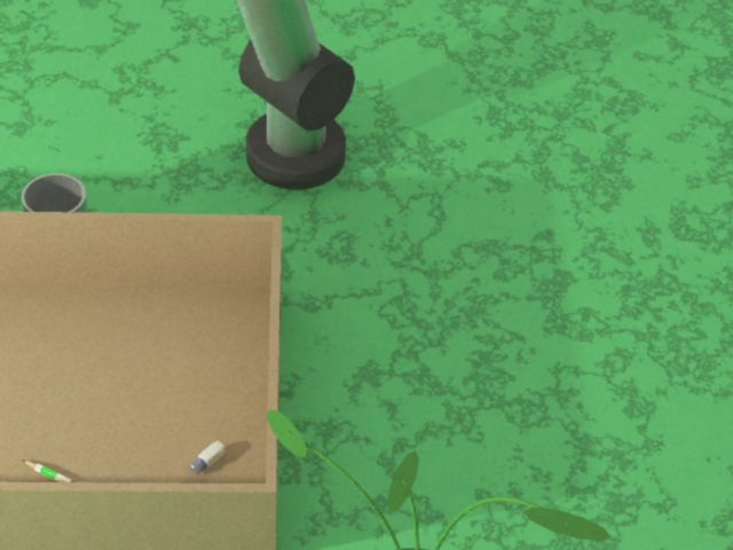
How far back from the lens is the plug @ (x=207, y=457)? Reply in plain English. The camera depth at the plug @ (x=207, y=457) is 1.8 m.
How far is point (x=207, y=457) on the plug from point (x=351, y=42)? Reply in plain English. A string stretched from point (x=207, y=457) on the plug to point (x=351, y=42) would measure 0.78 m.
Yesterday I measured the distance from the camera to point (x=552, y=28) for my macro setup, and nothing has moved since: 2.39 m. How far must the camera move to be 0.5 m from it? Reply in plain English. It works out to 1.89 m.
